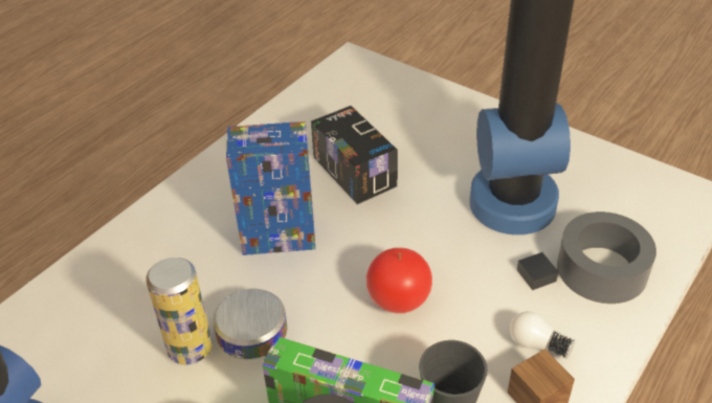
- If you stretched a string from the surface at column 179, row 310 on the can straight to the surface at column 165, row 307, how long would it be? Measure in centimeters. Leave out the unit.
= 1.5
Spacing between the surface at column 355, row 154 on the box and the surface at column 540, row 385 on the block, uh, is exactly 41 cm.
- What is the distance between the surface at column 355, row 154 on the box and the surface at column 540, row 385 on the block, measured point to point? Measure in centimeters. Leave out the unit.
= 41
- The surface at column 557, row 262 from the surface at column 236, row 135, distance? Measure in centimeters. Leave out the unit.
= 43.8
